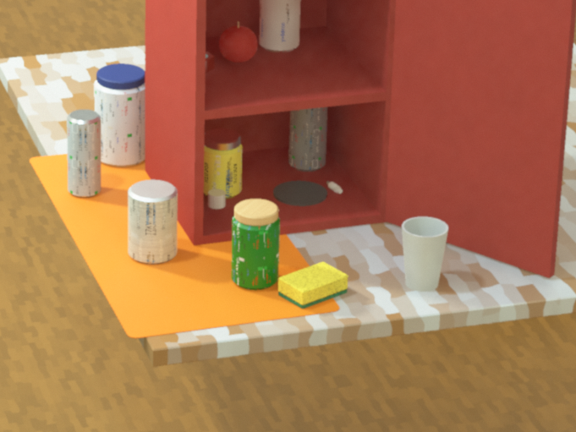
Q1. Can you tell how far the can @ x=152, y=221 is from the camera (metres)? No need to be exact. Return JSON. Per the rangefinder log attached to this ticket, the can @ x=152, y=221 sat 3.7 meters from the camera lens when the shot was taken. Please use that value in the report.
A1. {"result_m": 3.7}

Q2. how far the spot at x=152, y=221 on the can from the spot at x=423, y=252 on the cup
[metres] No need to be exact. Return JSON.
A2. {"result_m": 0.4}

